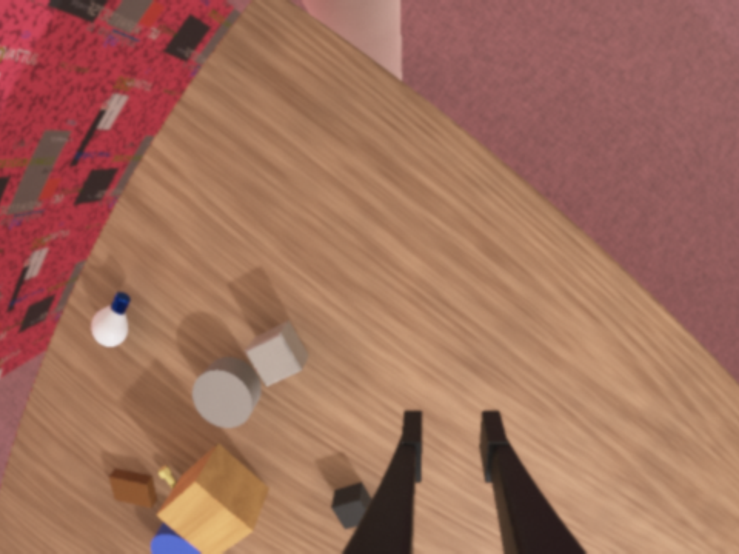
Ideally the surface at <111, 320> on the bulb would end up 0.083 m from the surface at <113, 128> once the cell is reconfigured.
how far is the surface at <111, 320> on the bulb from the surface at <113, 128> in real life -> 0.678 m
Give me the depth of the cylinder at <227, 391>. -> 0.323 m
